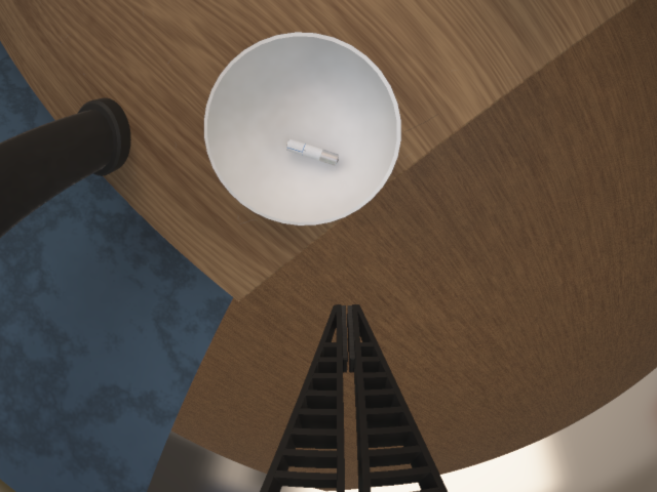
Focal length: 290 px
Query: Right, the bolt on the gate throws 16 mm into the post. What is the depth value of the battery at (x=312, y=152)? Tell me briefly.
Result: Close to 230 mm.
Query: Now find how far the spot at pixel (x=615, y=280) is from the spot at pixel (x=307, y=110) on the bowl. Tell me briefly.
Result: Roughly 1950 mm in a straight line.
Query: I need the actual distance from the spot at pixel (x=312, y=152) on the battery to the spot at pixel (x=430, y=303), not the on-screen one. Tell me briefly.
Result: About 1210 mm, straight-line.
